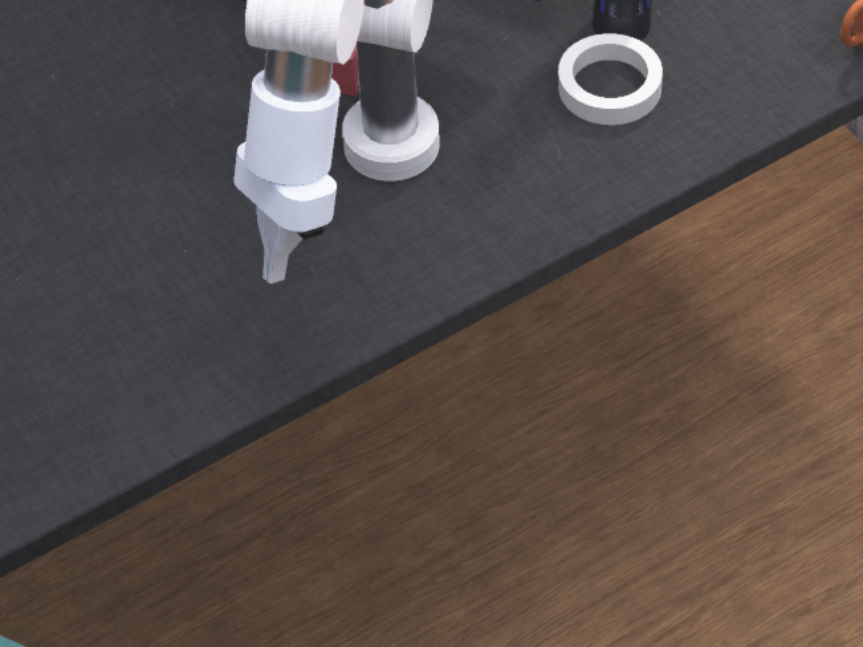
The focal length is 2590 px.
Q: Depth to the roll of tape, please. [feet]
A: 8.5
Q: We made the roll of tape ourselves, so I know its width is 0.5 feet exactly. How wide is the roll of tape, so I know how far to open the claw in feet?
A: 0.5
